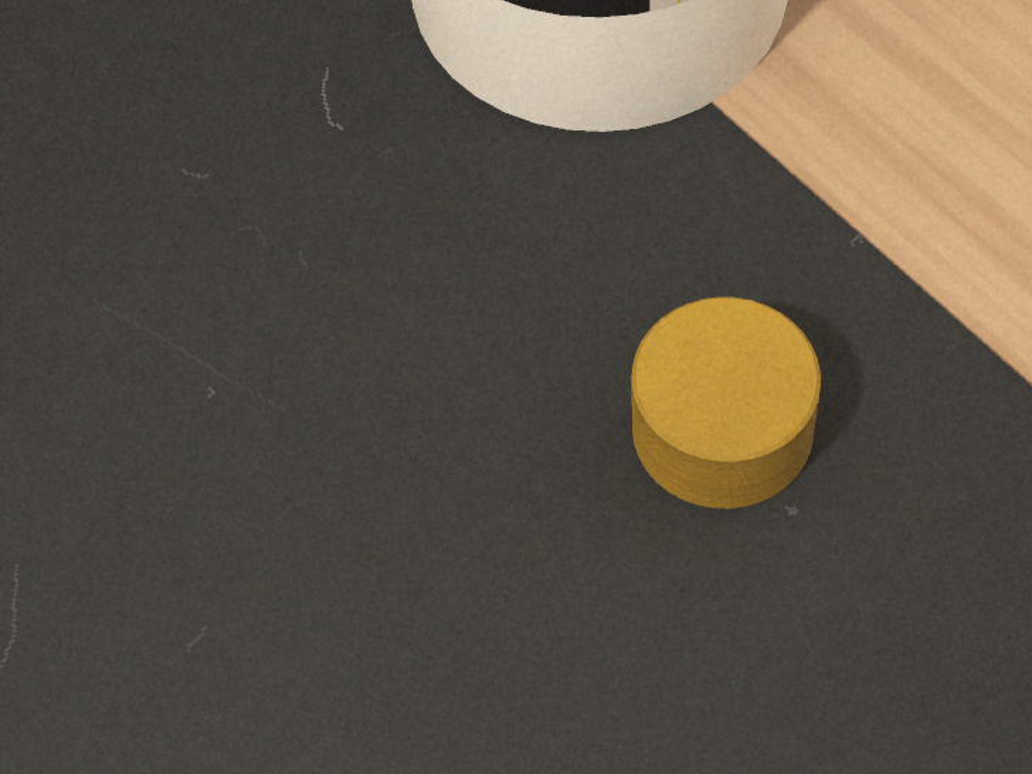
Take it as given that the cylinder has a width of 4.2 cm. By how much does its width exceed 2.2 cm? 2 cm
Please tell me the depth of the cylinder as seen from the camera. 49.2 cm
